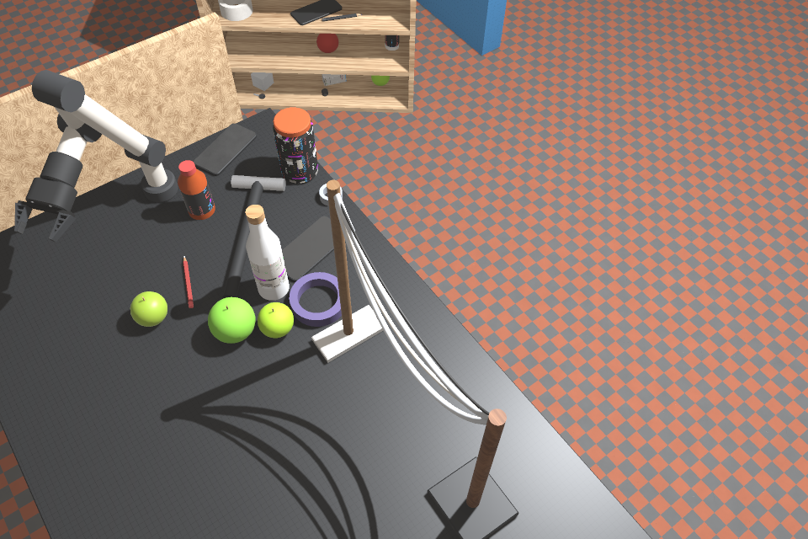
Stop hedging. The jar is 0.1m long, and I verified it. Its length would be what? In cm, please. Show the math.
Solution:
Physical size ~ 10.0 cm (as stated)
So the length is 10.0 cm.
